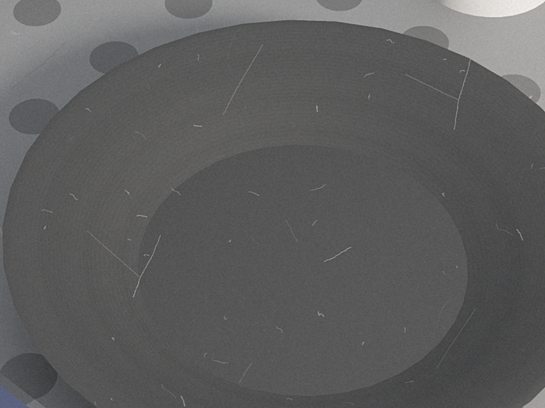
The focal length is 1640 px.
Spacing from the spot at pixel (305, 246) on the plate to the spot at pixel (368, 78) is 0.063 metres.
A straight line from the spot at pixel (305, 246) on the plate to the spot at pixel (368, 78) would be 0.063 metres long.
